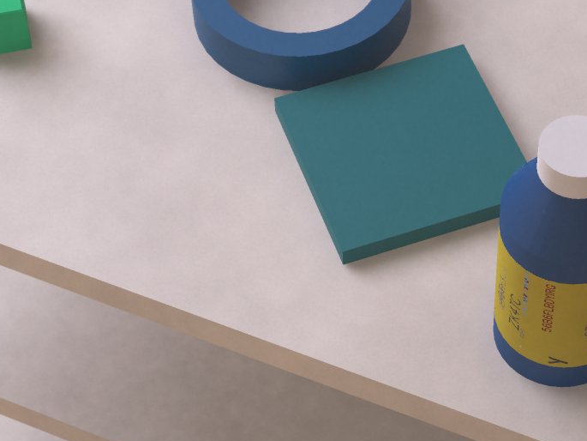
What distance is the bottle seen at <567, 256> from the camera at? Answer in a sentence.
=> The distance between the lens and the bottle seen at <567, 256> is 75.4 cm.
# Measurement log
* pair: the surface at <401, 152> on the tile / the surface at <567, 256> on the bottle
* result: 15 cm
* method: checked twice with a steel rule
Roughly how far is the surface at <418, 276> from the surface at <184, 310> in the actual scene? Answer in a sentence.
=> Between the surface at <418, 276> and the surface at <184, 310>, the distance is 9.9 cm.
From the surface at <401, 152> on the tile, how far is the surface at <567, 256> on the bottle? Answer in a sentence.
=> A string stretched from the surface at <401, 152> on the tile to the surface at <567, 256> on the bottle would measure 15 cm.
